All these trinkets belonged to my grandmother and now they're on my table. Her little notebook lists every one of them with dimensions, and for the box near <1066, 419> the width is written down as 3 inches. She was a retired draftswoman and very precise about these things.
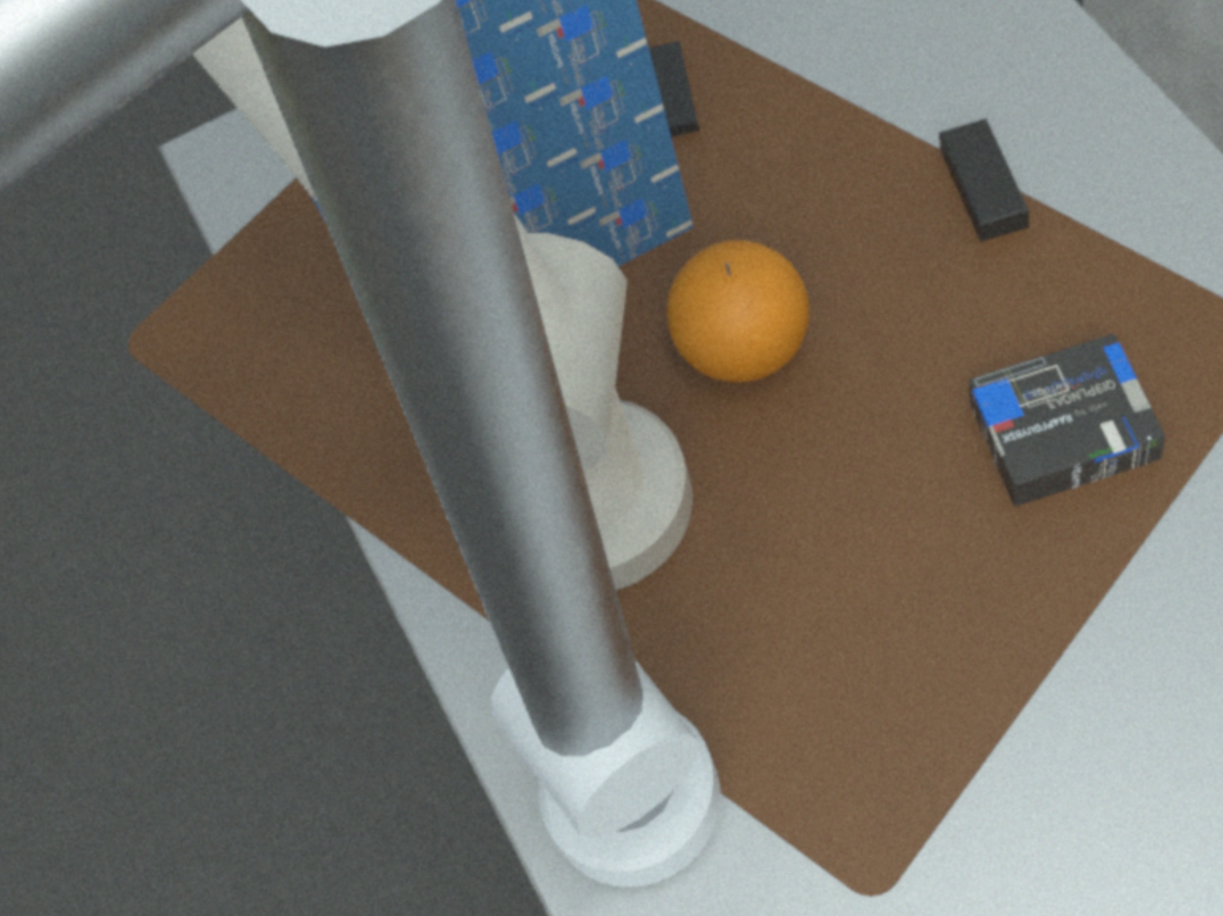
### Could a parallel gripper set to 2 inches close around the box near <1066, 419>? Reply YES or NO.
NO

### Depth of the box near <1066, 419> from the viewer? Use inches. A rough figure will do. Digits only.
33

